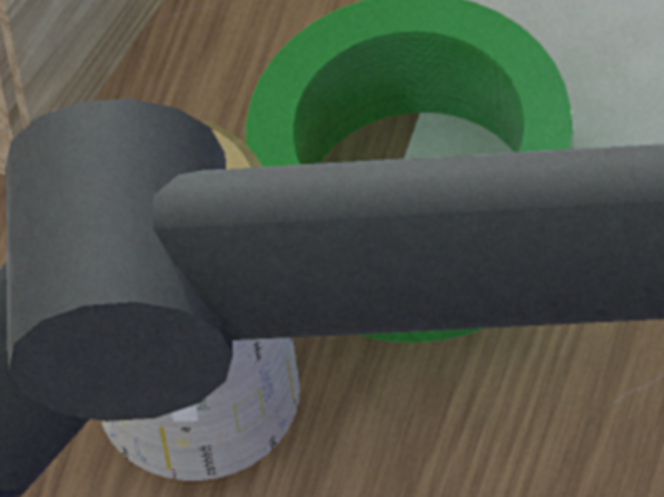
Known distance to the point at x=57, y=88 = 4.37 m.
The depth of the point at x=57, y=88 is 4.37 m.
